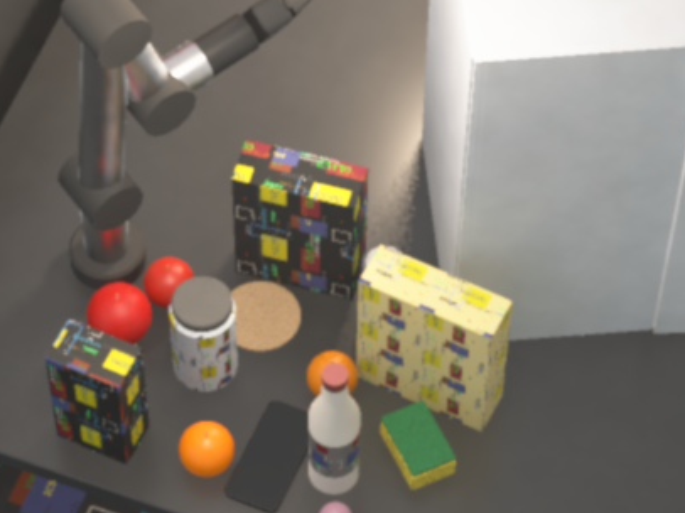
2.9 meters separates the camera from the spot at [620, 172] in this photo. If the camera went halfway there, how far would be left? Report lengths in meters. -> It works out to 1.45 meters.
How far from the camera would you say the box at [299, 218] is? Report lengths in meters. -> The depth is 3.08 meters.
